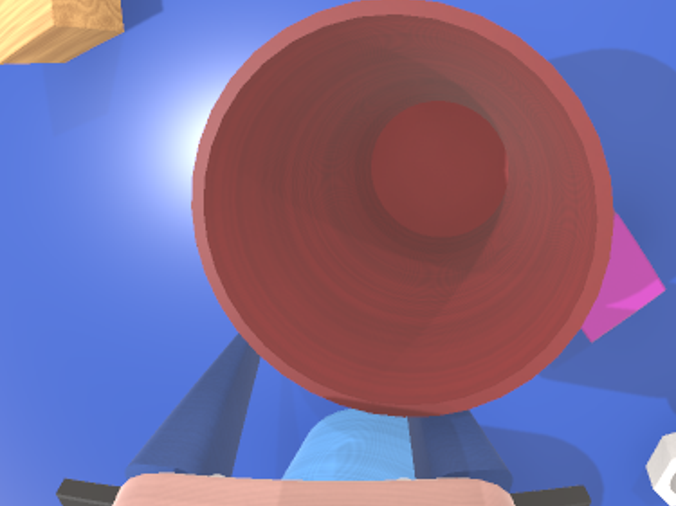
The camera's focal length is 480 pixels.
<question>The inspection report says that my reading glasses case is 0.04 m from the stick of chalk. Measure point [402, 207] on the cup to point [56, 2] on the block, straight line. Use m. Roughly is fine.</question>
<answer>0.17 m.</answer>
